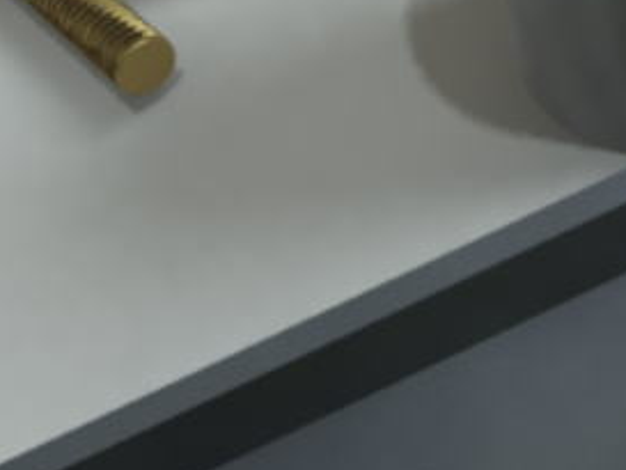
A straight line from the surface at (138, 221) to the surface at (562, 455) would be 10.6 centimeters long.
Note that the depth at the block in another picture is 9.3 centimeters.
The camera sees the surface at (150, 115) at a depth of 21.3 centimeters.
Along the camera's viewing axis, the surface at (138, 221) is 20.2 centimeters out.
